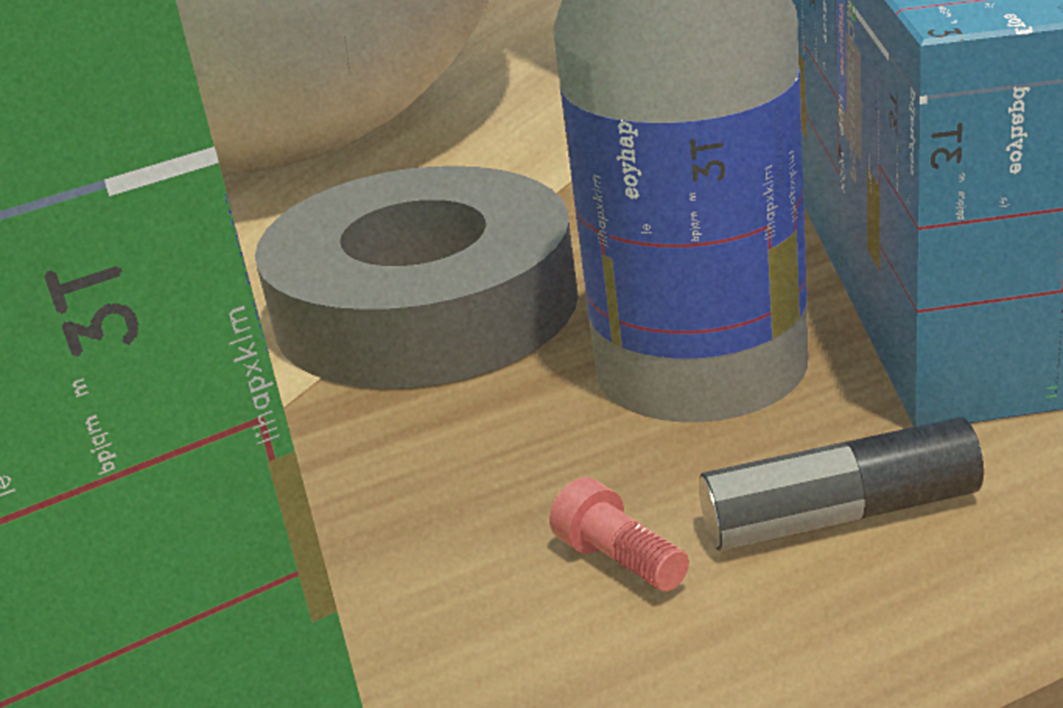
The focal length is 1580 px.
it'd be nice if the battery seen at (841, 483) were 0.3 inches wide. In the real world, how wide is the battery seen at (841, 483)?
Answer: 0.5 inches
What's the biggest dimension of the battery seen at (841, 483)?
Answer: 2 inches
